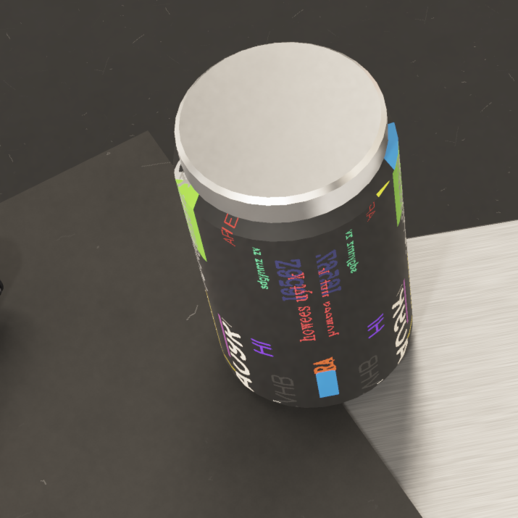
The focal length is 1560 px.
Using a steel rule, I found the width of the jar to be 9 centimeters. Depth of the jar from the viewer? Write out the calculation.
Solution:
Physical size ≈ 9.0 cm (from the question)
Edge pixels: (190, 233), (403, 216)
Size in the image = √((403 - 190)² + (233 - 216)²) = 214 px
Distance from the camera = focal length · physical size / size in the image = 1560 · 9.0 / 214 = 65.6 cm
